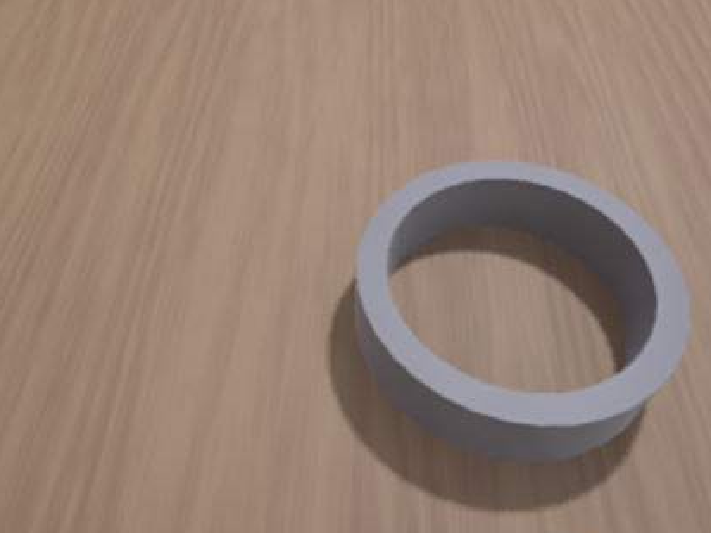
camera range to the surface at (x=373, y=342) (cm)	18
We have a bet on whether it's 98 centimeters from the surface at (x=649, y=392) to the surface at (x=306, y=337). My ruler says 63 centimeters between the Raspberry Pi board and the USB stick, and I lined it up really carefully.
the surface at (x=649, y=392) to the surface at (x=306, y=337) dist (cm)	9.6
